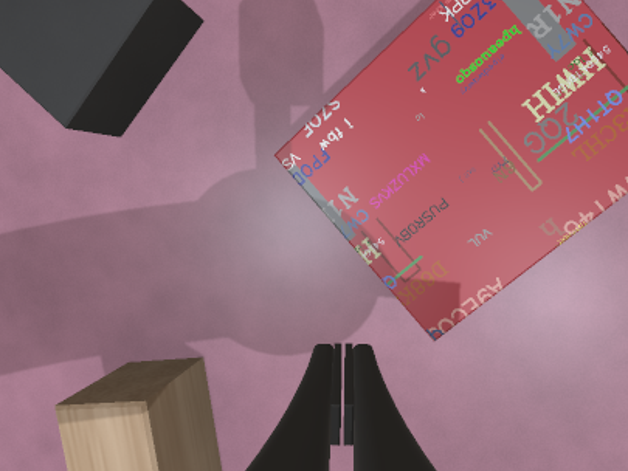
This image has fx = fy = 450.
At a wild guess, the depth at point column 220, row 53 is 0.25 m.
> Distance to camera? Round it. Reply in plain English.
0.21 m or so.
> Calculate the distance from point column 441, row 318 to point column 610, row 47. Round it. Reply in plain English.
Estimated: 0.1 m.
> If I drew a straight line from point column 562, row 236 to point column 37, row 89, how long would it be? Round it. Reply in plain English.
It's about 0.21 m.
